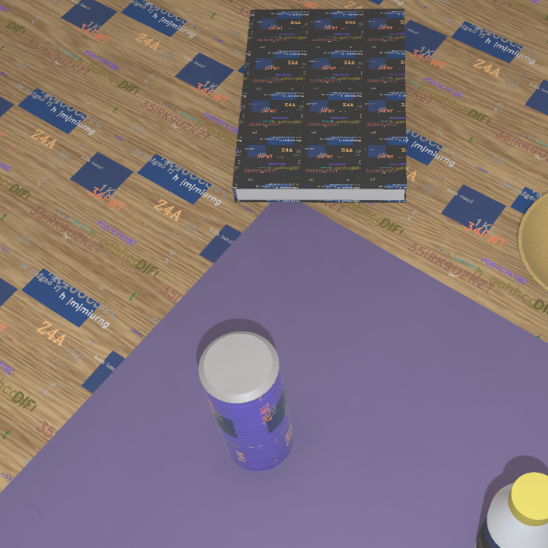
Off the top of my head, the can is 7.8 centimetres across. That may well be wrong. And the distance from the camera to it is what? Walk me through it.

True size ≈ 5.0 cm
Edge pixels: (213, 413), (284, 389)
Size in pixels = √((284 − 213)² + (413 − 389)²) = 75 px
Focal length ≈ 870 px
Depth = focal length × true size / size in pixels = 870 × 5.0 / 75 = 58.0 cm
